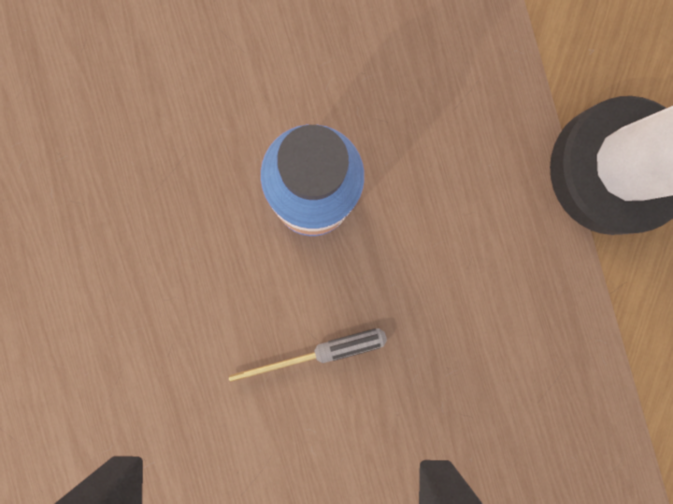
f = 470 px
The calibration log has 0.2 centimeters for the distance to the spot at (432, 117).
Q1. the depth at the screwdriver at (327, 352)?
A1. 29.5 centimeters.

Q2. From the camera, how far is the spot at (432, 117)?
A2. I think there's been a mix-up: it looks like 31.4 centimeters, not 0.2 centimeters.

